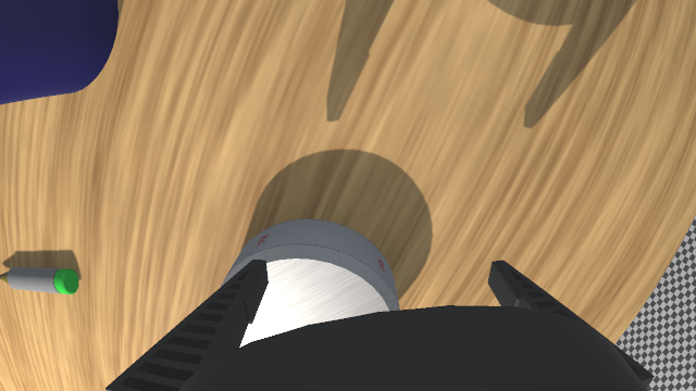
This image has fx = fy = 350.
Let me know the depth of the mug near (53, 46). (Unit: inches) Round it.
4 inches
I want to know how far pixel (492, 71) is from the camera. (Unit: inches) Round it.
6 inches
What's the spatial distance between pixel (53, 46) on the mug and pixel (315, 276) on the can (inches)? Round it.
6 inches
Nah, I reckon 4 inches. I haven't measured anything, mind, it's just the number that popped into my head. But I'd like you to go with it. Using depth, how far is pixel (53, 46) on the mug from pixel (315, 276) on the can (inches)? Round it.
6 inches
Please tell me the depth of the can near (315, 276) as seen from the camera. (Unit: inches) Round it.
5 inches
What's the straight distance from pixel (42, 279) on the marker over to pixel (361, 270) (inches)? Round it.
8 inches
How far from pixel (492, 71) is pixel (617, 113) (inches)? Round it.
3 inches
